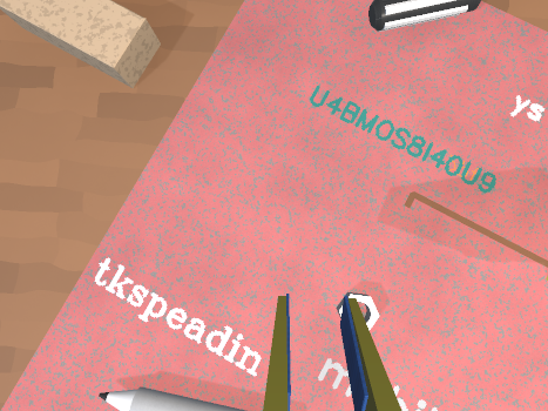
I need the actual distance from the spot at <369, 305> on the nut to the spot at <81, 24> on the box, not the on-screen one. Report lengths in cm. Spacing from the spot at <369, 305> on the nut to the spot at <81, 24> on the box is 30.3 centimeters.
30.3 centimeters
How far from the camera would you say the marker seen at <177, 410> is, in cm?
26.1 centimeters
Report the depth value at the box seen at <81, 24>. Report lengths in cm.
27.8 centimeters
